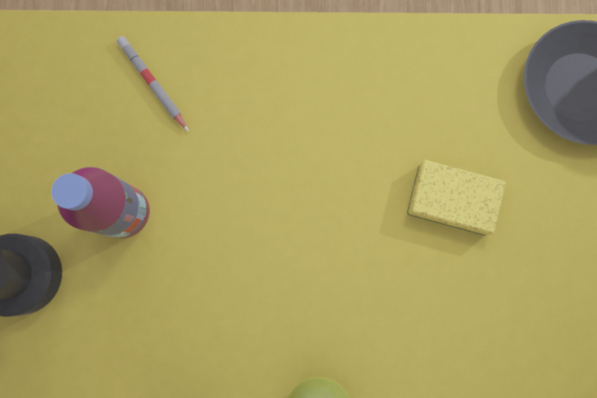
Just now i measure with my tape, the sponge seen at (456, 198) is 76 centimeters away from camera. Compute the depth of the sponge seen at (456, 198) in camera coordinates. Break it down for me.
Distance: about 76.0 cm (as stated)
So the depth is 76.0 cm.
